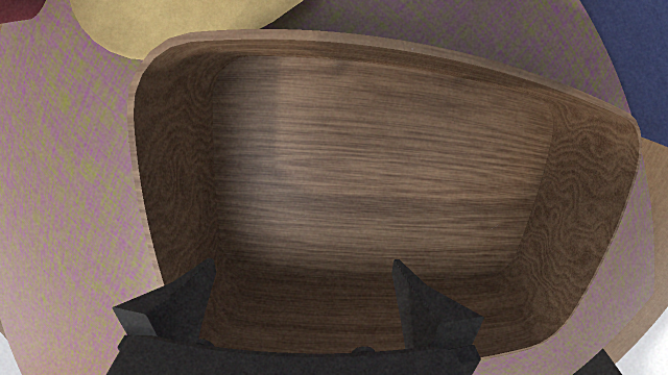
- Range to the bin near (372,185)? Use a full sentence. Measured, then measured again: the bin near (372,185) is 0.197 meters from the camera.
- Seen from the camera, the bin near (372,185) lies at a depth of 0.197 meters.
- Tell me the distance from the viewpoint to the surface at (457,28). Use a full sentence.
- The z-distance from the camera to the surface at (457,28) is 0.16 meters.
